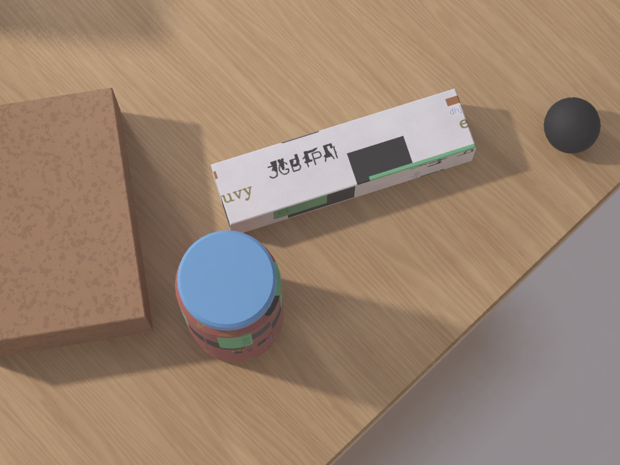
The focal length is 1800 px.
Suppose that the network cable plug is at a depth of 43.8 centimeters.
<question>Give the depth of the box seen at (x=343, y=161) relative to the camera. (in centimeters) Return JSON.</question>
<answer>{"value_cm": 124.9}</answer>
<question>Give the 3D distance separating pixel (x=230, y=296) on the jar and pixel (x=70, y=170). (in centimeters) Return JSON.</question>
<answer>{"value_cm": 17.1}</answer>
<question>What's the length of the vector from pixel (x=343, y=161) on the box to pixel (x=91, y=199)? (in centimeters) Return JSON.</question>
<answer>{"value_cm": 17.6}</answer>
